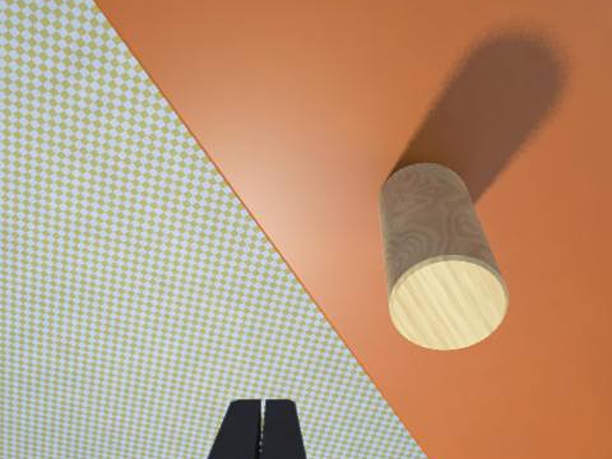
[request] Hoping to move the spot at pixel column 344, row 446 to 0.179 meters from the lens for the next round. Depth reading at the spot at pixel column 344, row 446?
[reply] ~1.524 meters.
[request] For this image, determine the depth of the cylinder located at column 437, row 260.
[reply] ~0.181 meters.
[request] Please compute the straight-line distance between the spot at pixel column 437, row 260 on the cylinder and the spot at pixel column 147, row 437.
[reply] ~1.513 meters.
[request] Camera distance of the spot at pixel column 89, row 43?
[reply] ~1.04 meters.
